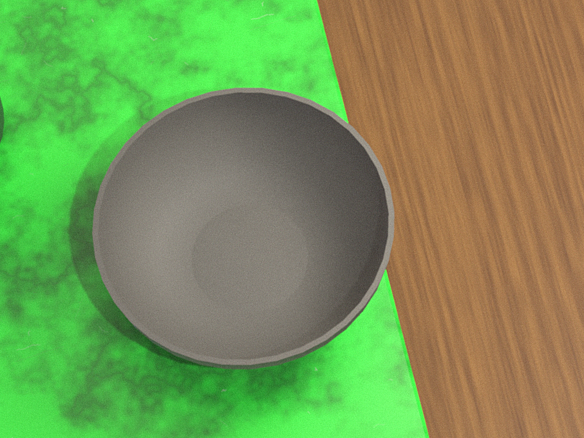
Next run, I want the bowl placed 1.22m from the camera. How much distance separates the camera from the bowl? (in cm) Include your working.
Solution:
Physical size: about 16.0 cm
Edge pixels: (93, 224), (393, 232)
Apparent size = sqrt((393 - 93)^2 + (232 - 224)^2) = 300 px
Focal length: about 2650 px
Depth = focal length * physical size / apparent size = 2650 * 16.0 / 300 = 141.3 cm
